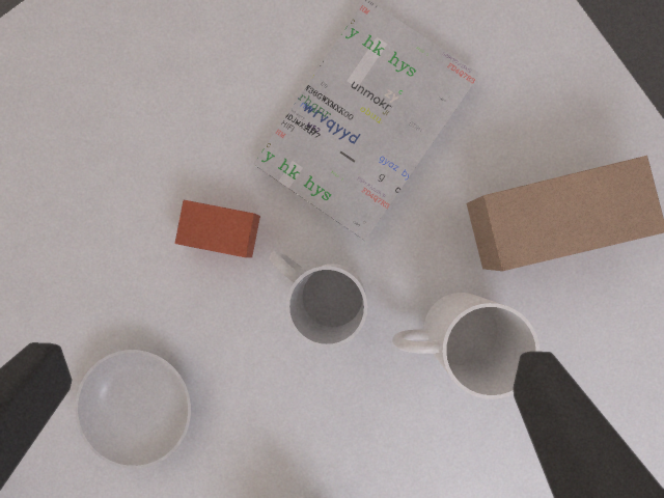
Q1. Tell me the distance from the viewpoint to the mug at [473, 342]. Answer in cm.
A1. 50.2 centimeters

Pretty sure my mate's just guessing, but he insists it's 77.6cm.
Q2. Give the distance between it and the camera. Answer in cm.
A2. 50.2 centimeters

